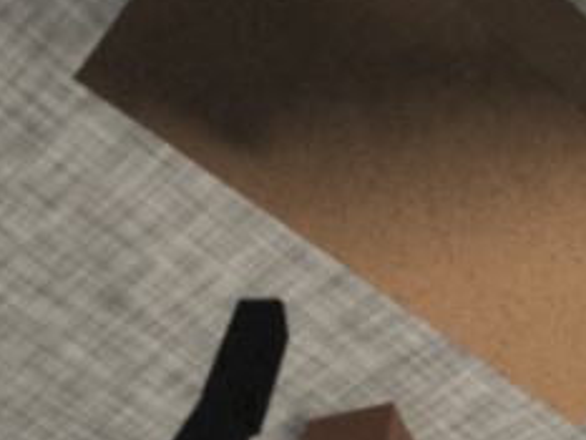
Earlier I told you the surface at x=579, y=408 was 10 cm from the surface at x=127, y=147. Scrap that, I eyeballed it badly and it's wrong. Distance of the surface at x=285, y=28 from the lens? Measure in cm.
18.8 cm
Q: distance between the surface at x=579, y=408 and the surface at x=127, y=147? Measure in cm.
17.4 cm
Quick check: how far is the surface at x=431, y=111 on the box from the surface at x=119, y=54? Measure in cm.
7 cm
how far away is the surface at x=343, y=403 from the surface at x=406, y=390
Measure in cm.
2.7 cm
